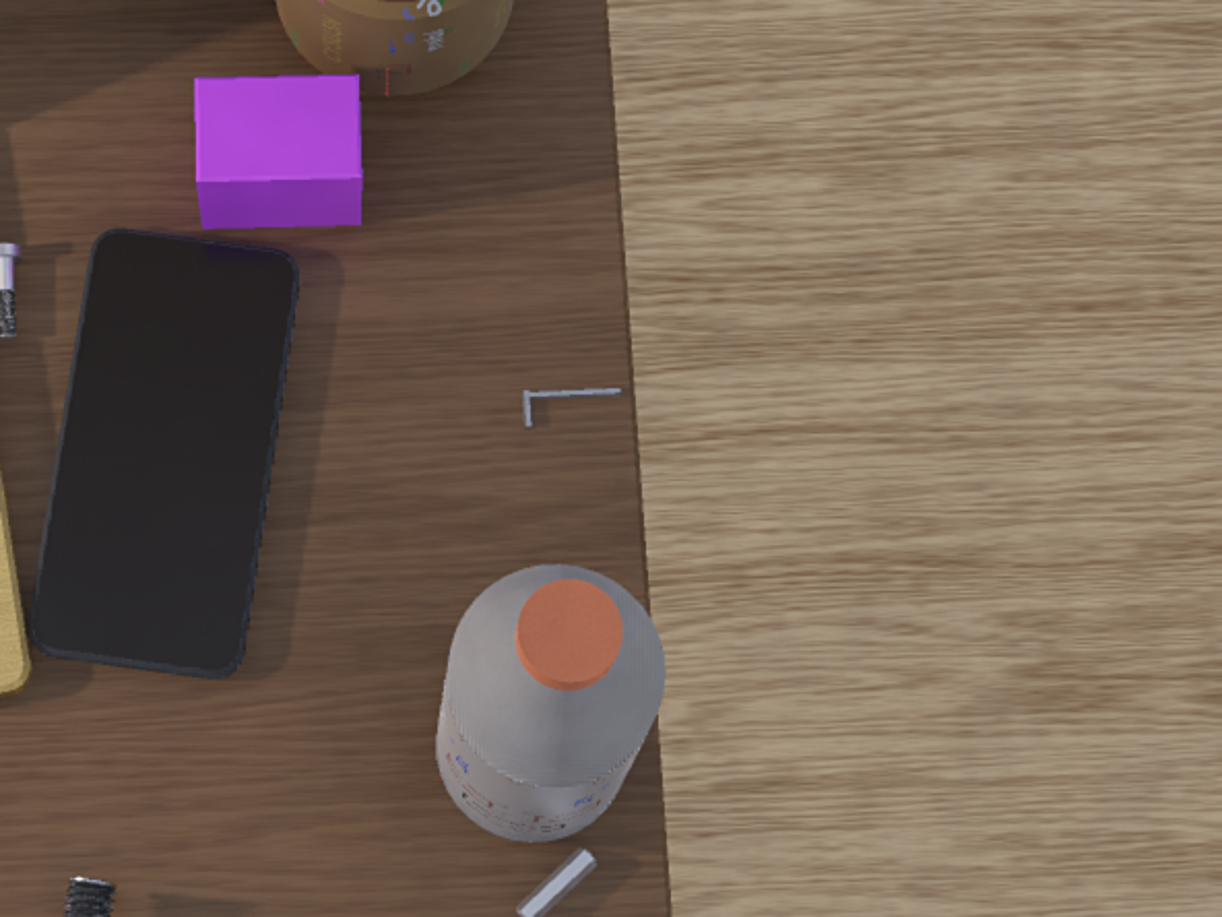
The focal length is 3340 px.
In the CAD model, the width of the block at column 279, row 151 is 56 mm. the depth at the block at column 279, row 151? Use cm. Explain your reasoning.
Physical size = 5.6 cm (your figure)
Edges: (196, 153), (359, 149)
Size in the image = √((359 − 196)² + (153 − 149)²) = 163 px
Depth = focal length × physical size ÷ size in the image = 3340 × 5.6 ÷ 163 = 114.7 cm
